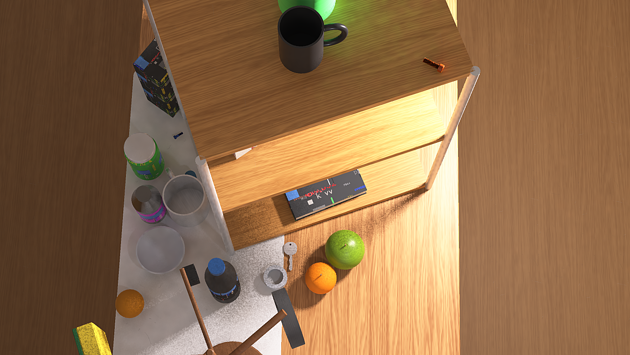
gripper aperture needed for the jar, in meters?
Around 0.06 m, I'd say.
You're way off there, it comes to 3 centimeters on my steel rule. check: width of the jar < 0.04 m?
yes
